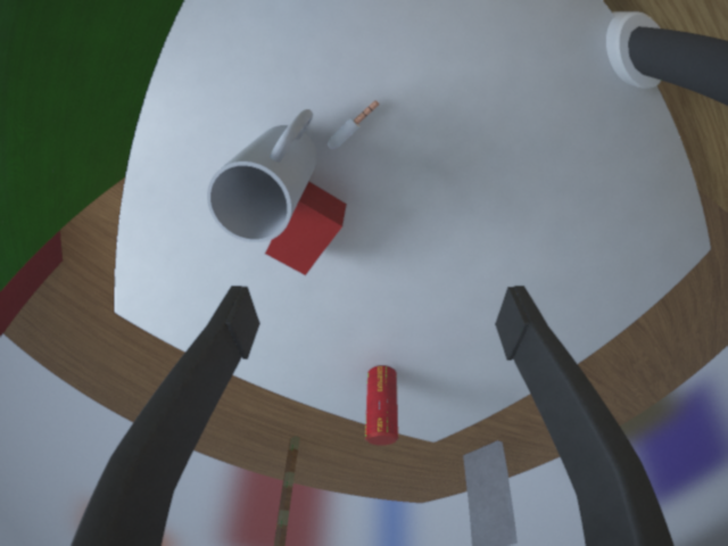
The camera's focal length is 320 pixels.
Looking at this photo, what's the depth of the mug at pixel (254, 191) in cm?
29.4

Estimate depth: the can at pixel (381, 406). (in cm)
47

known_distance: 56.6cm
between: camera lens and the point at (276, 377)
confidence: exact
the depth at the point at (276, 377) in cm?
56.6

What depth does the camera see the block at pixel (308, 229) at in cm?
30.3

